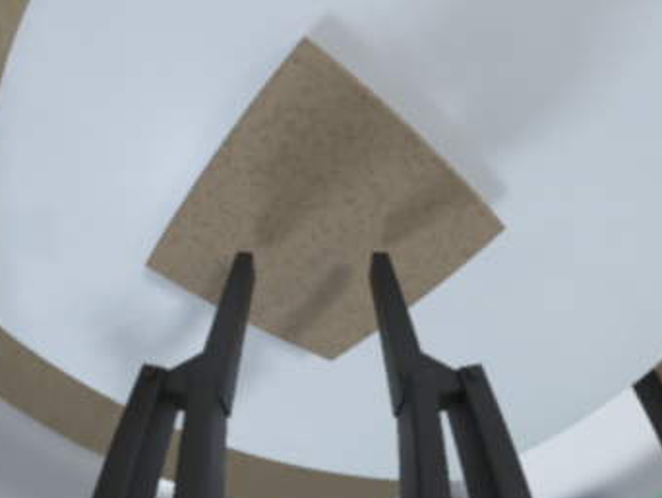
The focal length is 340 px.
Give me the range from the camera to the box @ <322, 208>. 12.8 cm
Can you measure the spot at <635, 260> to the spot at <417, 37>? 26 cm
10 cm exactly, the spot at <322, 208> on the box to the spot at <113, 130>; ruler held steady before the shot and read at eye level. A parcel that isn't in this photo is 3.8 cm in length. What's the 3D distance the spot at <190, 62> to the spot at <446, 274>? 14.5 cm
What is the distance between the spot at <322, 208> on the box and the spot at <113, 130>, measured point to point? 10 cm
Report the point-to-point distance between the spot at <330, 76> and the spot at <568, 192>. 14.9 cm
